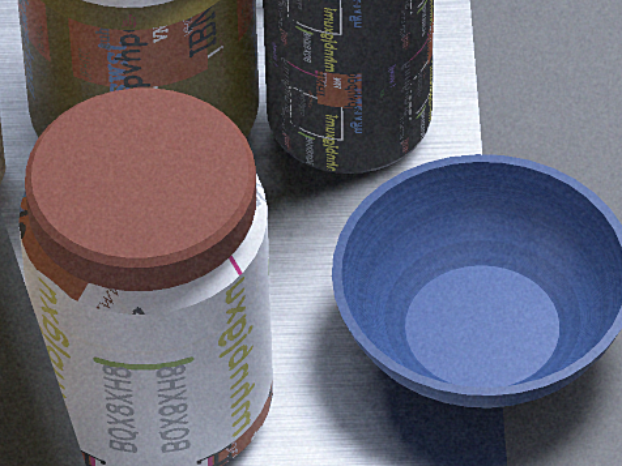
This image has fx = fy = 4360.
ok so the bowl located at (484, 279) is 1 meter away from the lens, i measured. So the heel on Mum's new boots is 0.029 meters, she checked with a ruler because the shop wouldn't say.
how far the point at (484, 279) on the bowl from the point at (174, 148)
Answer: 0.1 meters.
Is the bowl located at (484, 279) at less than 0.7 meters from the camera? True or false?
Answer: False.
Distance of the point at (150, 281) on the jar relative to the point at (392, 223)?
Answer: 0.1 meters.
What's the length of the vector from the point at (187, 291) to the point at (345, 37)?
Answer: 0.1 meters.
